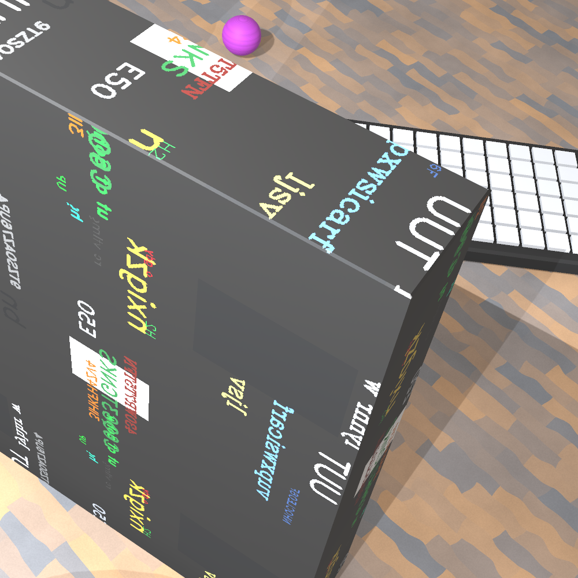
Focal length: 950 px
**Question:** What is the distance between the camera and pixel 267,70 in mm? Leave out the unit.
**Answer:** 814

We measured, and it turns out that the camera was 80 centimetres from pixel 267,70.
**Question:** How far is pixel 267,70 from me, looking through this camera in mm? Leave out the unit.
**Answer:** 800

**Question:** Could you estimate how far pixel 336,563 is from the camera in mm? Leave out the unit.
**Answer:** 483

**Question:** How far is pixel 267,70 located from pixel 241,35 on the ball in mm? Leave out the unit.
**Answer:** 37

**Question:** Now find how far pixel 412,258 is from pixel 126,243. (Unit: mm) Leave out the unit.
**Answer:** 108

